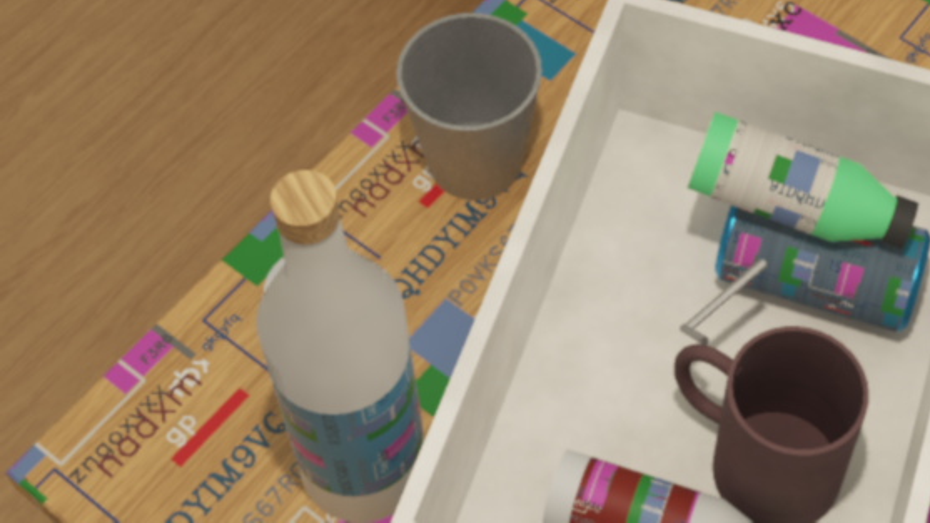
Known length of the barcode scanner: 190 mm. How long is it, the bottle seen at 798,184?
131 mm
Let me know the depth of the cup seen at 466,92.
1162 mm
